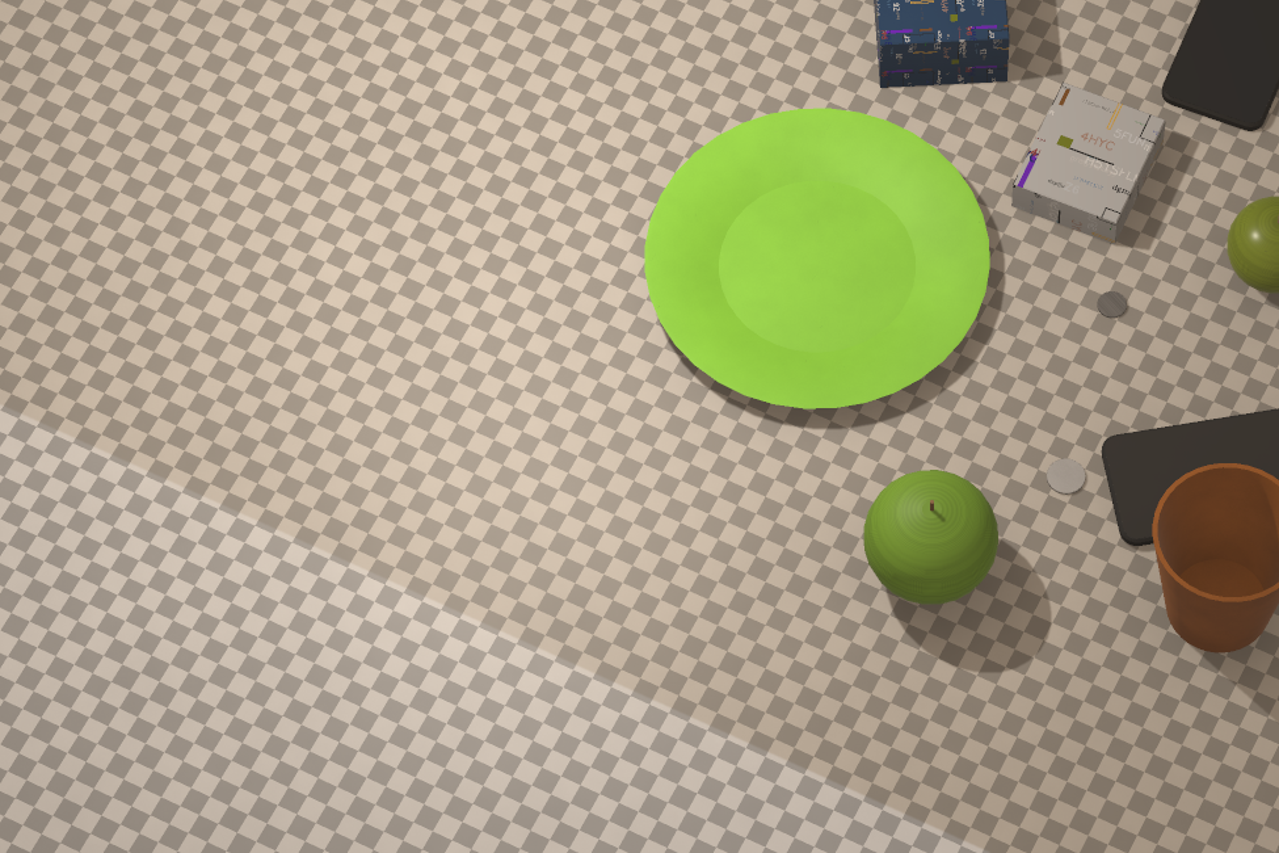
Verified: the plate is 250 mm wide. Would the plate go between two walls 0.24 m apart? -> No.
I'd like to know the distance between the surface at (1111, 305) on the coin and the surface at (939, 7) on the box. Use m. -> It comes to 0.26 m.
